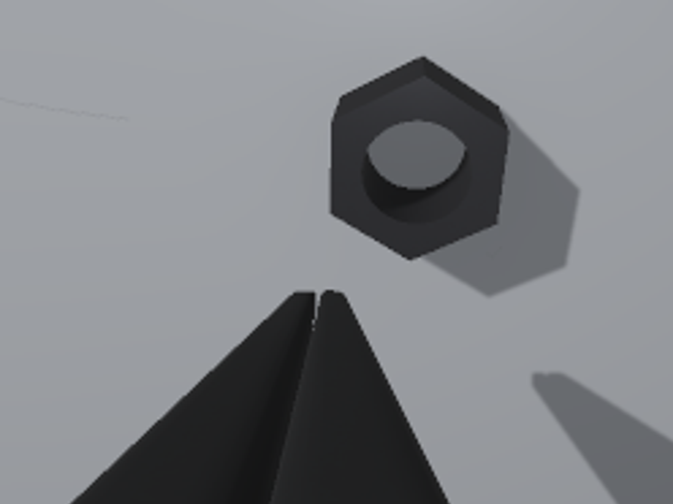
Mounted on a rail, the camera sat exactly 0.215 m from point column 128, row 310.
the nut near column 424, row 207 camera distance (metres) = 0.173
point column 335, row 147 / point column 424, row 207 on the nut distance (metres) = 0.031
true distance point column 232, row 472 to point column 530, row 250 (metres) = 0.131
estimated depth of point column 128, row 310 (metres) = 0.215
